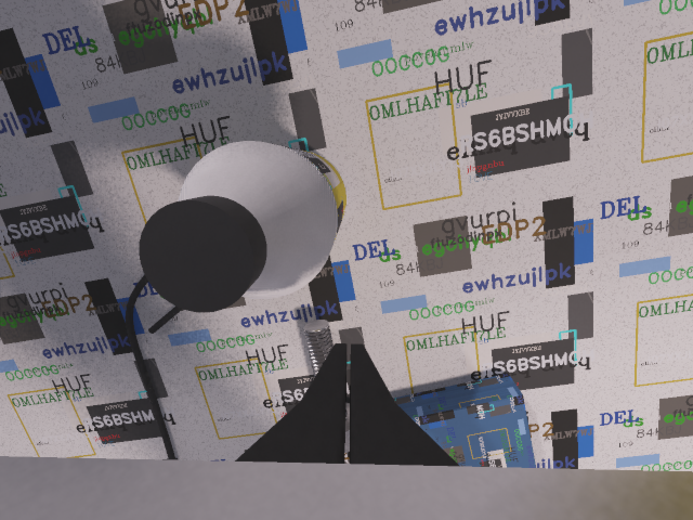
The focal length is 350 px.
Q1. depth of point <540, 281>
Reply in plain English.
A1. 263 millimeters from the camera.

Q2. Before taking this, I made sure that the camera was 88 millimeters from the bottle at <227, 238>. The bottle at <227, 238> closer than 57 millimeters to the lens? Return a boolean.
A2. False

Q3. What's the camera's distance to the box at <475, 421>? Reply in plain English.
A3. The depth is 265 millimeters.

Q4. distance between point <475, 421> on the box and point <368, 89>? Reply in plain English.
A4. I get 254 millimeters.

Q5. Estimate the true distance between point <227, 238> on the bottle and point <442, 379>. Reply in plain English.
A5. 252 millimeters

